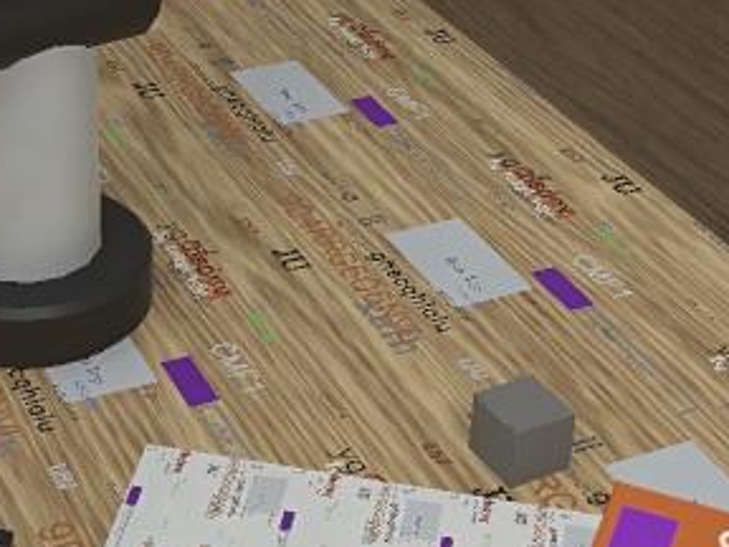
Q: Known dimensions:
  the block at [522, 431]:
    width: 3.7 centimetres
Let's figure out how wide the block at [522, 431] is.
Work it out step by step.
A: True span = 3.7 cm (given)
No estimate is needed, so the answer is 3.7 cm.
